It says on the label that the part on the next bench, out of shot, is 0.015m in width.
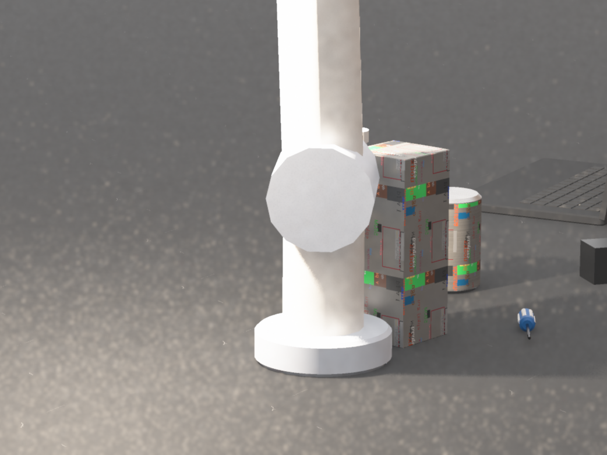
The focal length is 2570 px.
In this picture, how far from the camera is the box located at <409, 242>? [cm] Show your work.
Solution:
True span ≈ 9.1 cm
Opposite edges: (365, 243), (448, 245)
Span in pixels = √((448 - 365)² + (245 - 243)²) = 83 px
Depth = focal length · true span / span in pixels = 2570 · 9.1 / 83 = 281.8 cm
